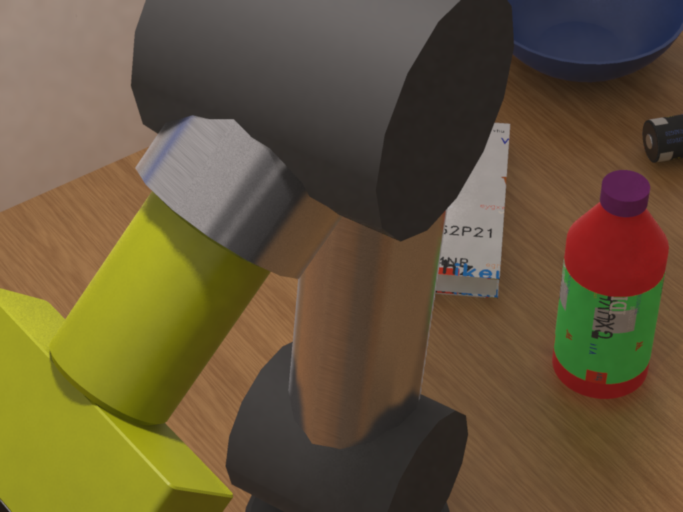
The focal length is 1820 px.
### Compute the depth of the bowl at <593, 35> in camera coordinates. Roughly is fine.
The camera is separated from the bowl at <593, 35> by 151 cm.

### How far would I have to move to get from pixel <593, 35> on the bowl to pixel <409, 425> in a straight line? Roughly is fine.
In the real scene, pixel <593, 35> on the bowl and pixel <409, 425> are separated by 60 cm, point to point.

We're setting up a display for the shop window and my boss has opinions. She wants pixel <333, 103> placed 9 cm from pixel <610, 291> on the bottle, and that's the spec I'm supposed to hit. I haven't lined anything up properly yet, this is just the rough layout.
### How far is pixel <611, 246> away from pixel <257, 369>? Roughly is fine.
As the crow flies, pixel <611, 246> to pixel <257, 369> is 26 cm.

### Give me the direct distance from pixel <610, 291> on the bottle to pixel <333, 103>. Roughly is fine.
From pixel <610, 291> on the bottle to pixel <333, 103> it is 57 cm.

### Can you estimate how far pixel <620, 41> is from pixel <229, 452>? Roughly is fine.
Between pixel <229, 452> and pixel <620, 41>, the distance is 62 cm.

